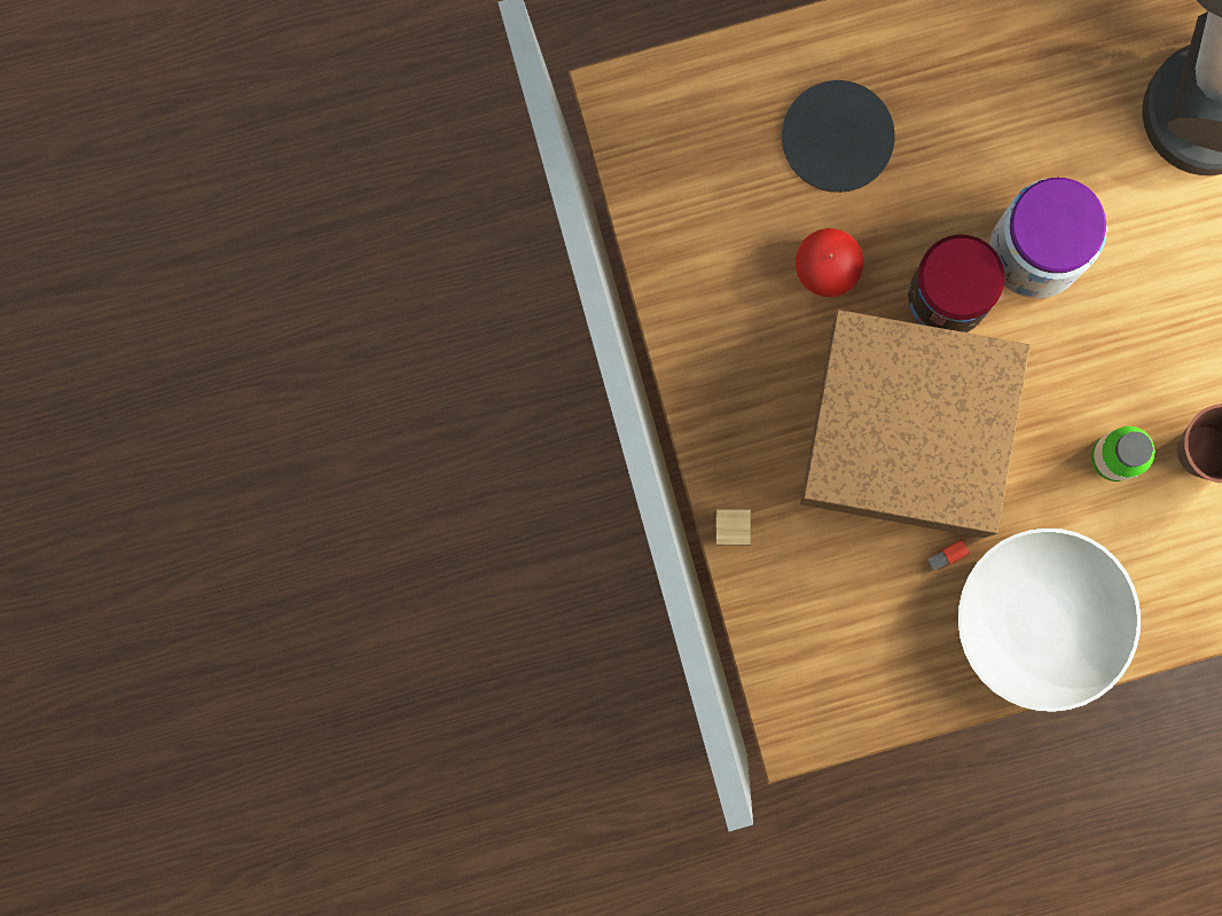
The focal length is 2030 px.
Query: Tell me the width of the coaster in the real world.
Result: 0.1 meters.
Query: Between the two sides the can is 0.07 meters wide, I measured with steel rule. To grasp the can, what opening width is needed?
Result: 0.07 meters.
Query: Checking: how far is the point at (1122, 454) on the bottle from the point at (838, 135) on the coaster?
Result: 0.38 meters.
